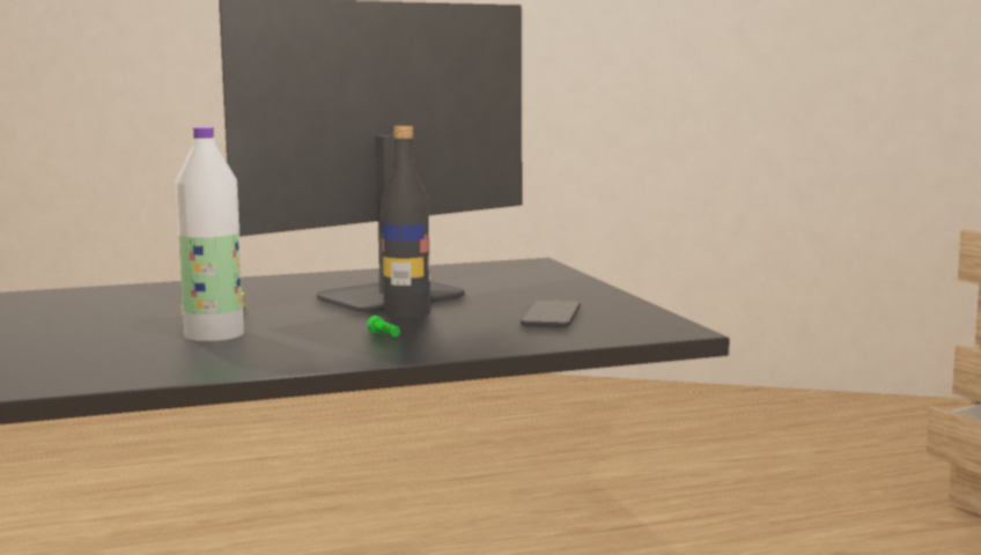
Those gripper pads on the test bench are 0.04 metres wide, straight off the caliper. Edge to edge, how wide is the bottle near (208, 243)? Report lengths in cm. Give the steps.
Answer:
Depth ≈ 174.6 cm
Opposite edges: (178, 235), (238, 232)
Size in pixels = √((238 − 178)² + (235 − 232)²) = 60 px
Focal length ≈ 1190 px
Physical size = depth × size in pixels / focal length = 174.6 × 60 / 1190 = 8.8 cm
